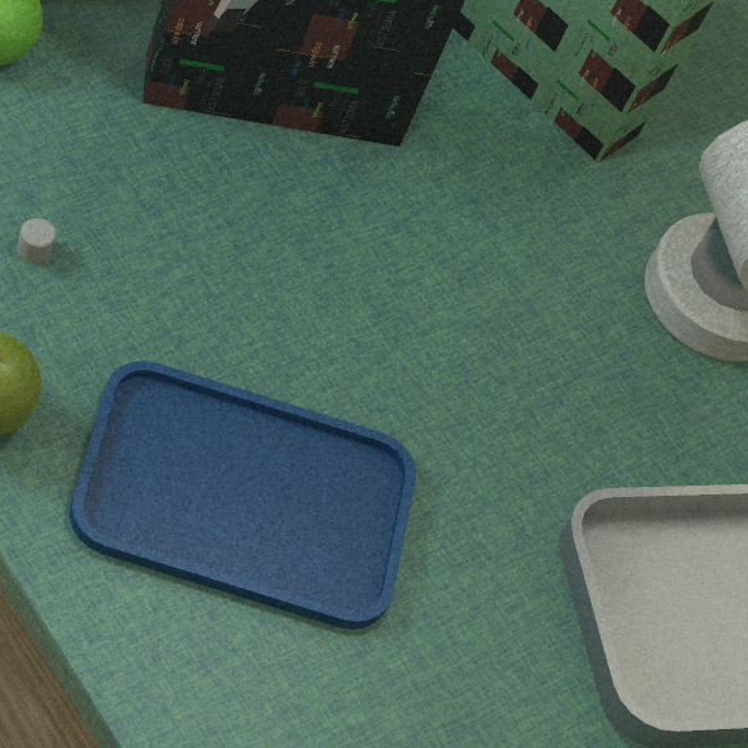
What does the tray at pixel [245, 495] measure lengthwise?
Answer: 0.23 meters
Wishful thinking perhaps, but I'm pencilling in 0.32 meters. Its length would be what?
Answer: 0.23 meters
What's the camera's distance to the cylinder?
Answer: 1.87 meters
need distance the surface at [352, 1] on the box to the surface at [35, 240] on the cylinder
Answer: 0.3 meters
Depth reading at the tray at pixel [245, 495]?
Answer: 1.8 meters
